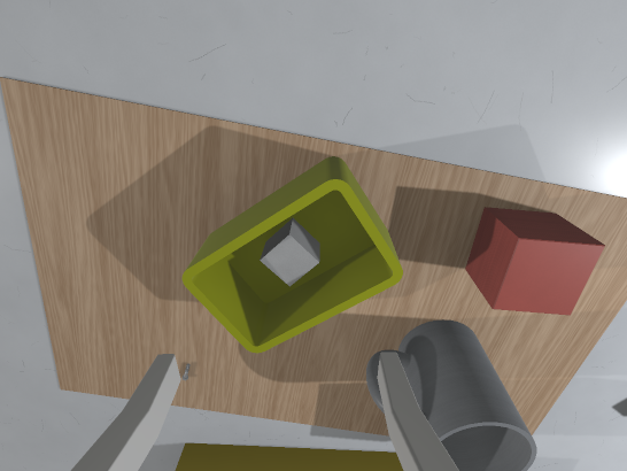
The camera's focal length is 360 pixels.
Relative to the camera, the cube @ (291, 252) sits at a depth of 0.23 m.
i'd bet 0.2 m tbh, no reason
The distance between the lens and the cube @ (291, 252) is 0.23 m.
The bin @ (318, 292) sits 0.25 m from the camera.
